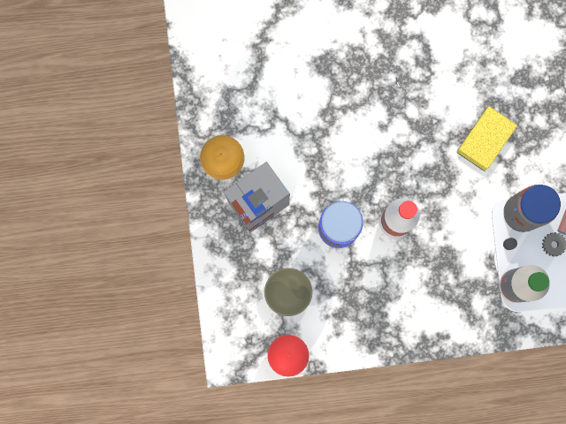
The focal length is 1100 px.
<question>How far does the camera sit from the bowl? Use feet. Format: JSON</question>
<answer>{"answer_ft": 6.8}</answer>
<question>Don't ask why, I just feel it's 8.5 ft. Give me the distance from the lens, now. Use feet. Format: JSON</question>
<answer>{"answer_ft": 6.8}</answer>
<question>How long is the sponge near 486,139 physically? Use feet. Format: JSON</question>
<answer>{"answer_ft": 0.3}</answer>
